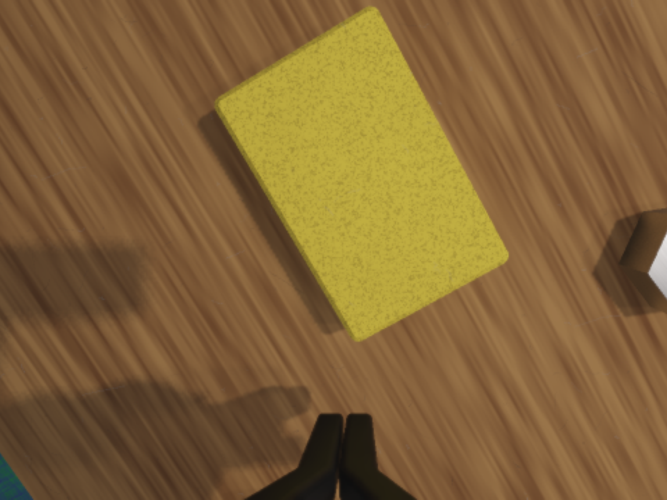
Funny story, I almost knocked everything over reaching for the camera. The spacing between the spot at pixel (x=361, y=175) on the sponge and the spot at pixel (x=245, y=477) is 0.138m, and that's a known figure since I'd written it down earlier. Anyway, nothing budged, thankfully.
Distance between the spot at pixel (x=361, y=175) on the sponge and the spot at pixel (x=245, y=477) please 0.138m.
